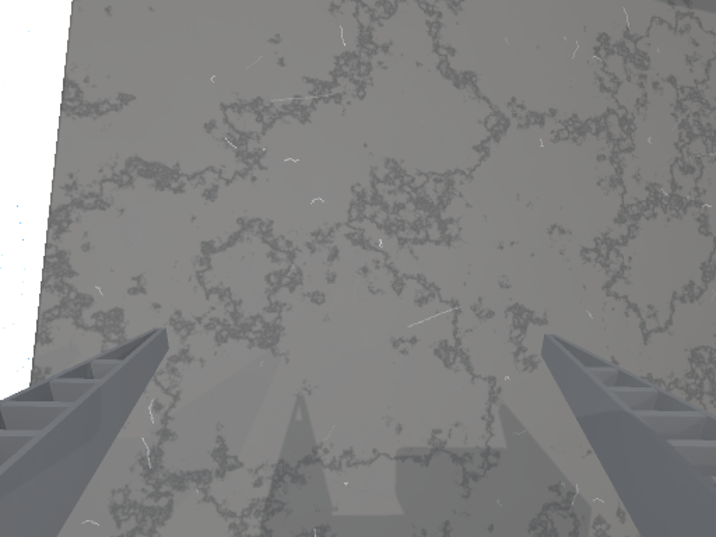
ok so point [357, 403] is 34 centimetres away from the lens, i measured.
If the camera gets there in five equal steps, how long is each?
6.8 centimetres
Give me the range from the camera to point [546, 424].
37 centimetres
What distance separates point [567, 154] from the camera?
39.5 centimetres
